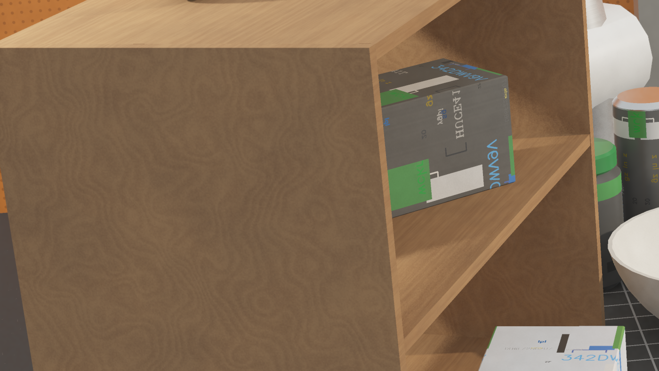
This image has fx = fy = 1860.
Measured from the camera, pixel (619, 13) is 156.3 centimeters away.
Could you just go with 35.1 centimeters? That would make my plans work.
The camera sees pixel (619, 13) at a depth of 156.3 centimeters.
